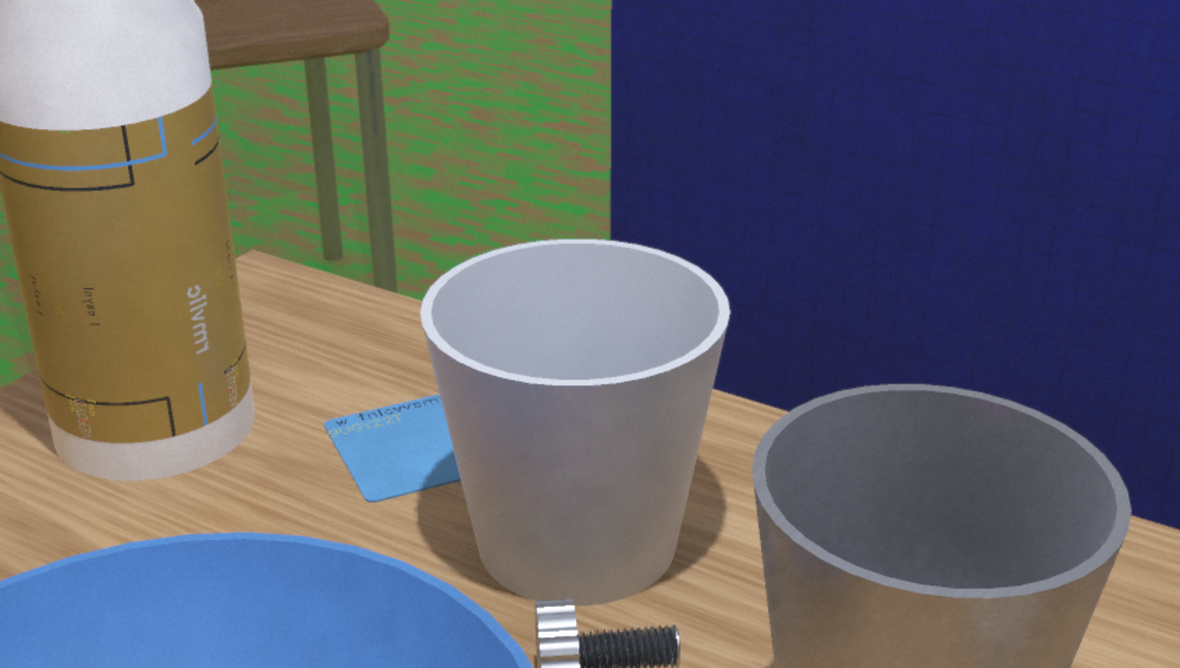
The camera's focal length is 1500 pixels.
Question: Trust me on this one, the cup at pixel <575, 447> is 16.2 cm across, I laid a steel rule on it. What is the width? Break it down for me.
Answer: True size ≈ 16.2 cm (given)
So the width is 16.2 cm.
